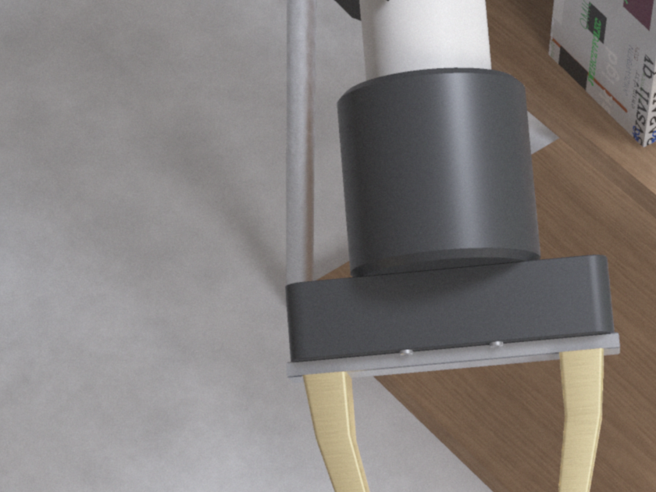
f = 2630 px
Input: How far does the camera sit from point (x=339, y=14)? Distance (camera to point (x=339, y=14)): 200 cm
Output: 200 cm, going by the figure you gave.
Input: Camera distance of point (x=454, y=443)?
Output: 170.8 cm.
